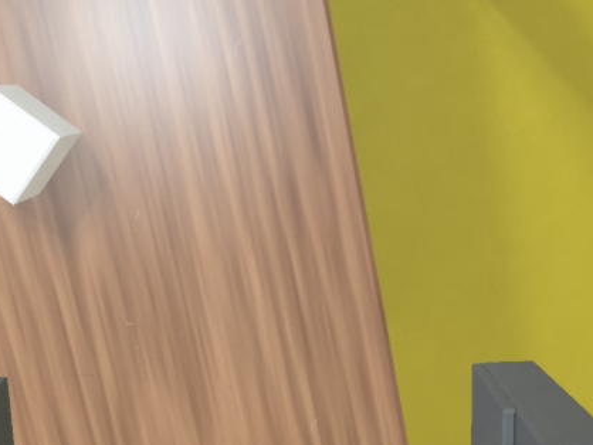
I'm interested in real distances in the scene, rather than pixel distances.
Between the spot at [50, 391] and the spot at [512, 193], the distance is 1 m.
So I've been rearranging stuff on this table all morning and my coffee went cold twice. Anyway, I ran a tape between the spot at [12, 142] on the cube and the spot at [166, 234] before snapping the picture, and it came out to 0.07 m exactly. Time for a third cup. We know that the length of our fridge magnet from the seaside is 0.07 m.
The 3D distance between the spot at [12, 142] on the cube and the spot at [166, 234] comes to 0.07 m.
